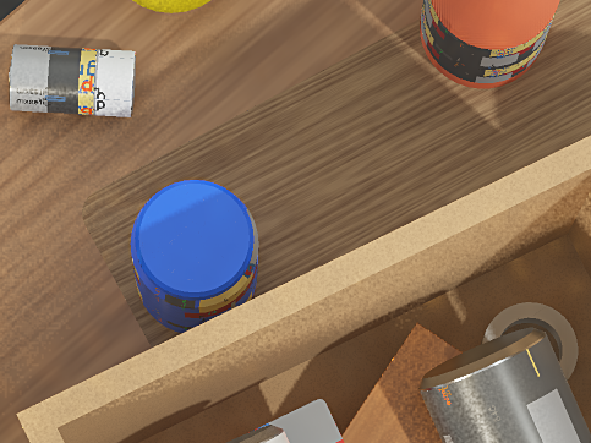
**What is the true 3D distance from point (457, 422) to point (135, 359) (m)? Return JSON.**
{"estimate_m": 0.19}

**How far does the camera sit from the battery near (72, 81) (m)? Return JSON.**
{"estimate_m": 2.1}

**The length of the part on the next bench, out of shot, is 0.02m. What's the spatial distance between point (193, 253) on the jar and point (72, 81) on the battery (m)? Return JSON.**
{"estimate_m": 0.15}

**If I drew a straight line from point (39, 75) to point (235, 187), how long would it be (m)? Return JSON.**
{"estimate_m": 0.11}

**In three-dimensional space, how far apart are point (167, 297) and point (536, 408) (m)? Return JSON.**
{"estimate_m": 0.18}

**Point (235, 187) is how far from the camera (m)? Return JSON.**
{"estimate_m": 2.12}

